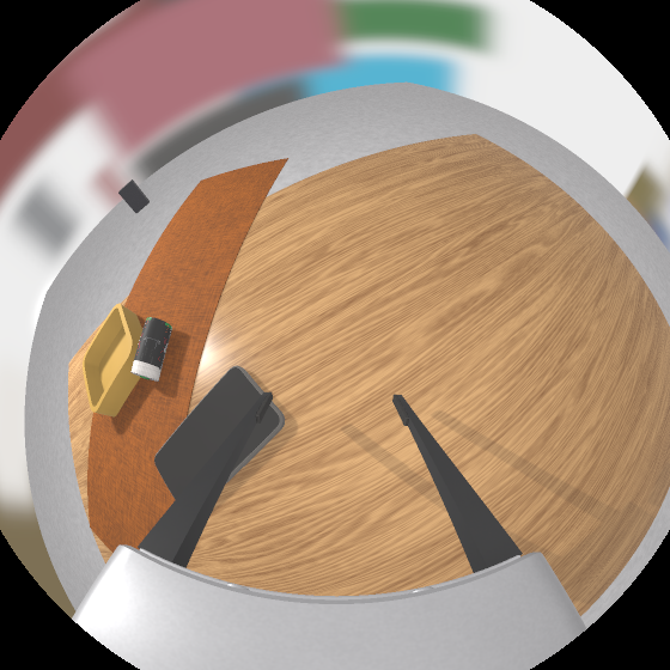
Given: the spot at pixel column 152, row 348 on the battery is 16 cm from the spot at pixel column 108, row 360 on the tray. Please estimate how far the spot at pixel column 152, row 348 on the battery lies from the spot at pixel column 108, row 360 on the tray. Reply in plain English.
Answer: It comes to 16 cm.
